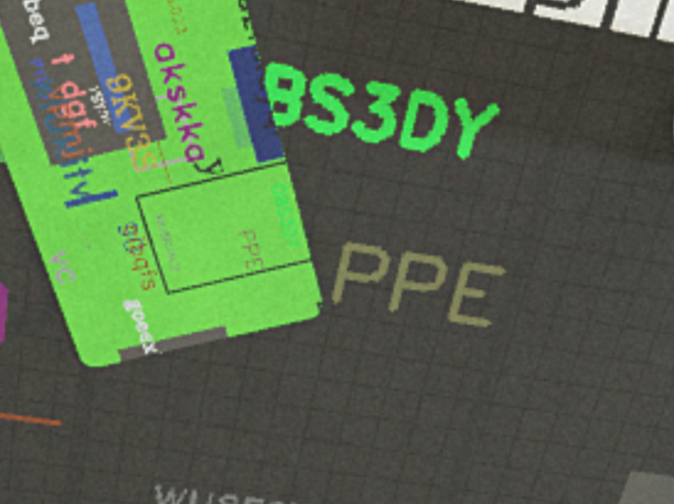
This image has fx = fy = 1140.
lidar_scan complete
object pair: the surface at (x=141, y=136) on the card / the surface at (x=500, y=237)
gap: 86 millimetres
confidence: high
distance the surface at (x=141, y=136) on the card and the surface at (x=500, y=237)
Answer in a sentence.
It comes to 86 millimetres.
